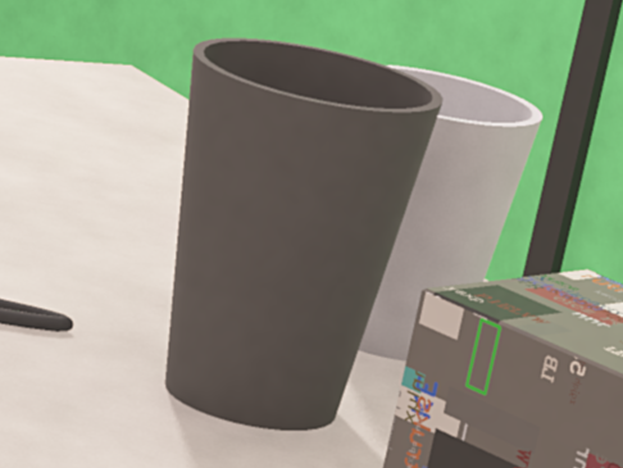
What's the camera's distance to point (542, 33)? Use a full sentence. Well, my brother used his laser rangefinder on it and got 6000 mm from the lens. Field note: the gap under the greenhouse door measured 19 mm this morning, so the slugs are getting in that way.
The camera is separated from point (542, 33) by 6000 mm.
